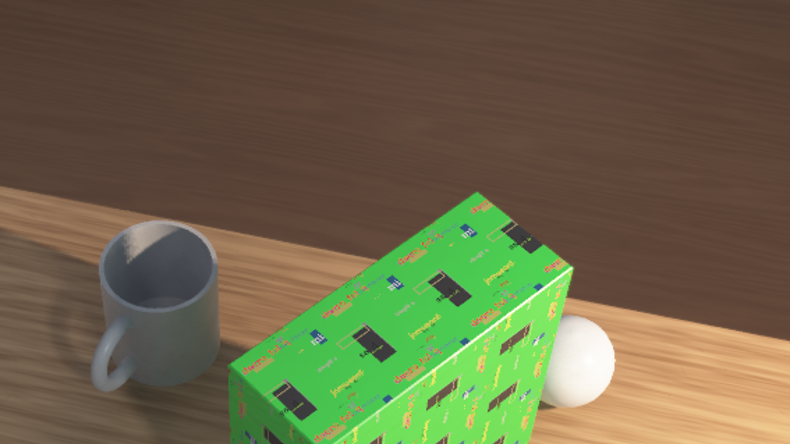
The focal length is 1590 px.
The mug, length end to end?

10.1 cm

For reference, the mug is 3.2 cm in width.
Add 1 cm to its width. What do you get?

4.2 cm

